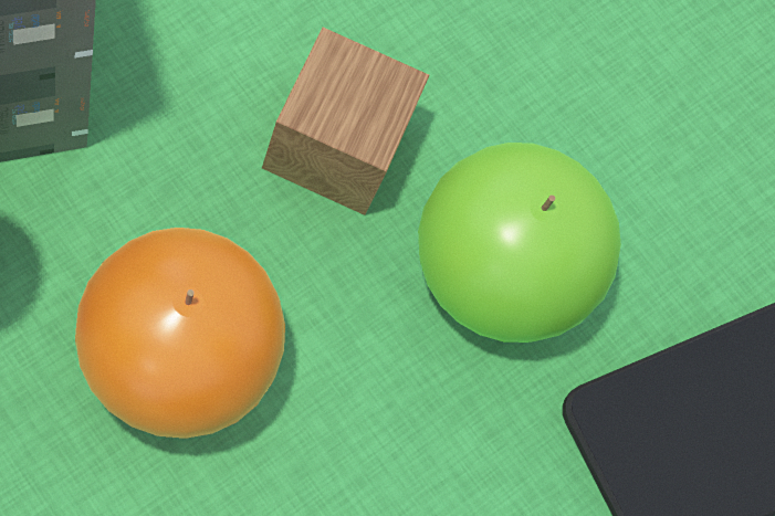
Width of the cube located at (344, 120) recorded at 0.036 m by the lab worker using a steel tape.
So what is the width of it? 0.036 m.
